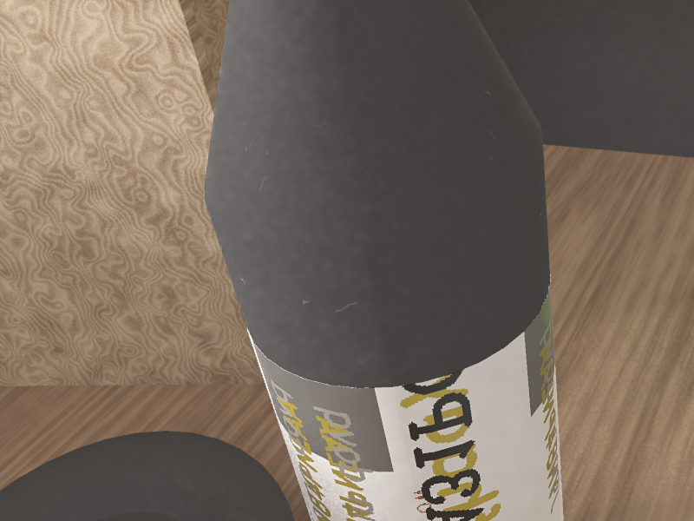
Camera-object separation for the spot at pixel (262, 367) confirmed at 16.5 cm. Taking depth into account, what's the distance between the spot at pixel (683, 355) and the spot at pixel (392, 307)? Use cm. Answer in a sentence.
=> The Euclidean distance from the spot at pixel (683, 355) to the spot at pixel (392, 307) measures 23.1 cm.
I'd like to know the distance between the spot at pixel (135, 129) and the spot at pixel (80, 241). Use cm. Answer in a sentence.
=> The spot at pixel (135, 129) and the spot at pixel (80, 241) are 6.5 cm apart.
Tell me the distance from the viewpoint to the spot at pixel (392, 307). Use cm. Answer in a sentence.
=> The camera depth at the spot at pixel (392, 307) is 13.3 cm.
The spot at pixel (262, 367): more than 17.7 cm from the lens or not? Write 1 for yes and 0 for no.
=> 0
